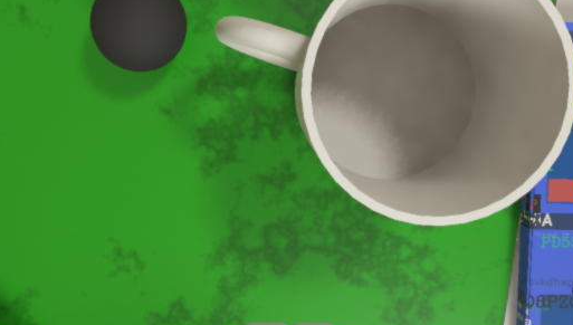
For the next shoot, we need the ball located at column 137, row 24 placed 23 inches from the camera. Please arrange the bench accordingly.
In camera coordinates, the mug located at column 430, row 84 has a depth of 12 inches.
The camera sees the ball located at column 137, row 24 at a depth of 10 inches.
